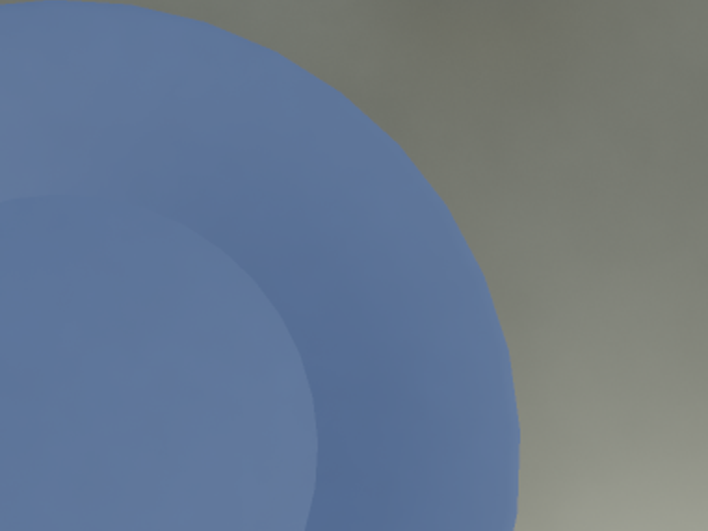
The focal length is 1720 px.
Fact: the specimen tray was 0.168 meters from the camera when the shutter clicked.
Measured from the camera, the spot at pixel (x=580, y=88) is 0.499 meters away.
